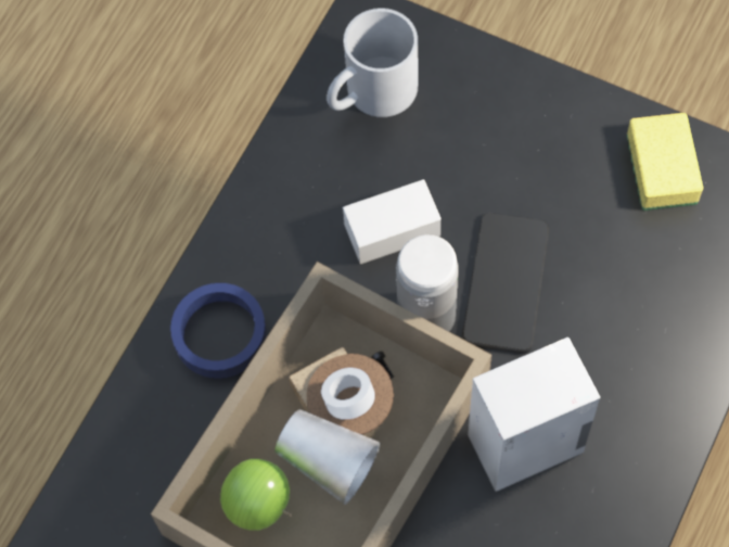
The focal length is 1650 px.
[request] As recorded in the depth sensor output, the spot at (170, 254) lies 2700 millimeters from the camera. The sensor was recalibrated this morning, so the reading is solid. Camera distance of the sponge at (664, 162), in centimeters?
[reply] The camera is 176 cm from the sponge at (664, 162).
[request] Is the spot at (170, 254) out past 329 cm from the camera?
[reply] nope
